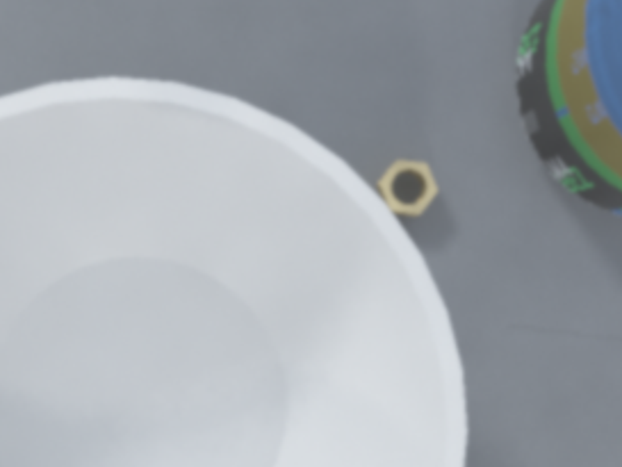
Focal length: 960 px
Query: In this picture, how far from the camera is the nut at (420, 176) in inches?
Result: Depth: 7.5in.
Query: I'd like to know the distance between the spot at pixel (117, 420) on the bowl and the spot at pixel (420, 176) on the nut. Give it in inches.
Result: Looks like 3in.
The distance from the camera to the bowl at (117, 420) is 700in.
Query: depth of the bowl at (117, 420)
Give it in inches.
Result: That 700in doesn't fit this picture. I'd estimate 7.1in.
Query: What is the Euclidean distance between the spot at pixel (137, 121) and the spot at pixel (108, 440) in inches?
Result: About 2.5in, straight-line.
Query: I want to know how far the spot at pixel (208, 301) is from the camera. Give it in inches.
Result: It's about 7.2in away.
